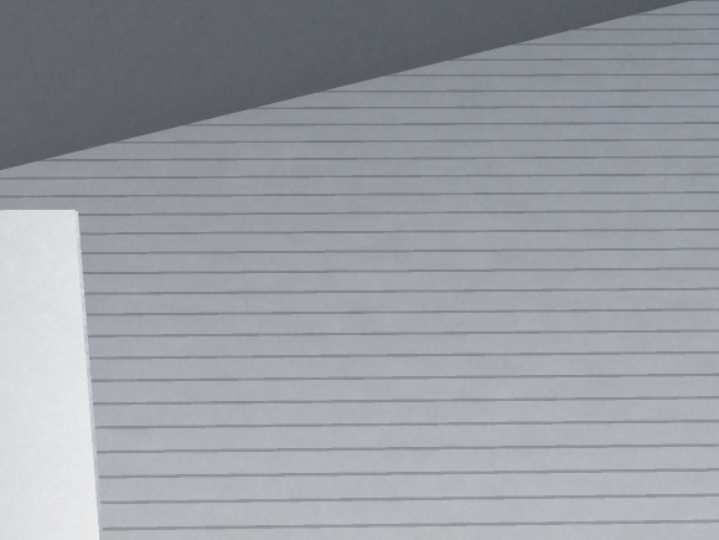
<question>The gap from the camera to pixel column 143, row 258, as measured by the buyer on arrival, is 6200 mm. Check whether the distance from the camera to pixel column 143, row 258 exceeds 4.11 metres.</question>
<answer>Yes</answer>
